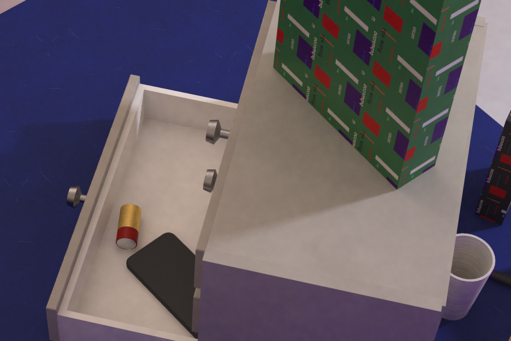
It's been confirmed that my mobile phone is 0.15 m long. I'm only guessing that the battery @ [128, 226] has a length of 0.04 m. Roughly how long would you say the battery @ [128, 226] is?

It measures roughly 0.06 m.

